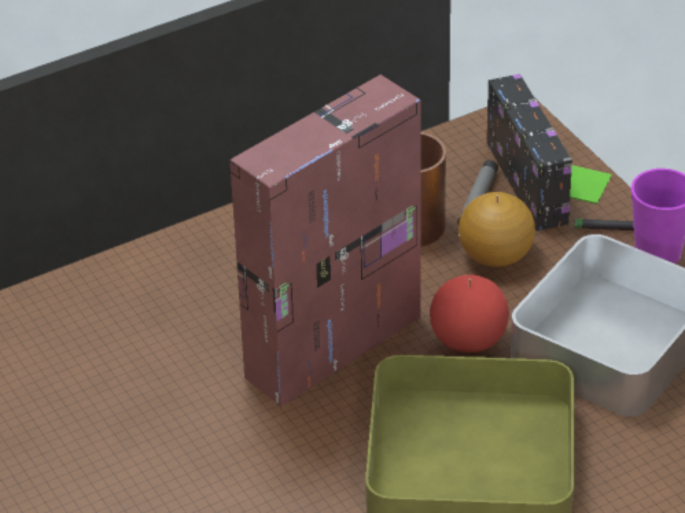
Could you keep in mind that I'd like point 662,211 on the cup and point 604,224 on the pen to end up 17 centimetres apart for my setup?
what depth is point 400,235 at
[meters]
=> 2.44
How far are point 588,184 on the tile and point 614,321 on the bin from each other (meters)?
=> 0.23
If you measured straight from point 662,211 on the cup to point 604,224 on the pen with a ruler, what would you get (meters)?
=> 0.12
